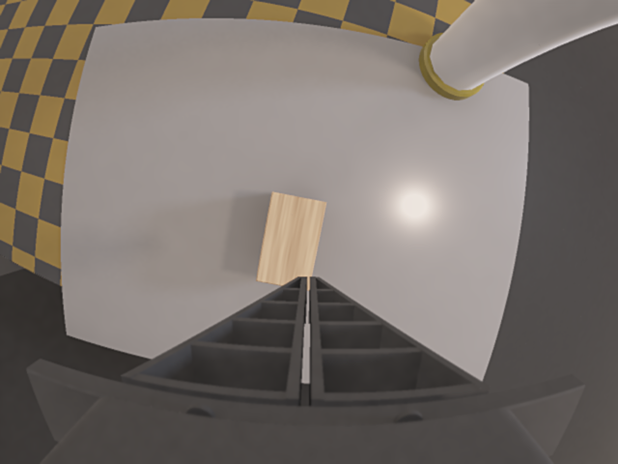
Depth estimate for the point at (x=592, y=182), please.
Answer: around 134.3 centimeters
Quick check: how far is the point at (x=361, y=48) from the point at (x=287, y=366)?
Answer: around 37.6 centimeters
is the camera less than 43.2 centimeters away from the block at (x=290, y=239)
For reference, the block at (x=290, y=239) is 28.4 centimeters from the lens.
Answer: yes
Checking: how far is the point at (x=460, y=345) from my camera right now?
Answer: around 37.9 centimeters
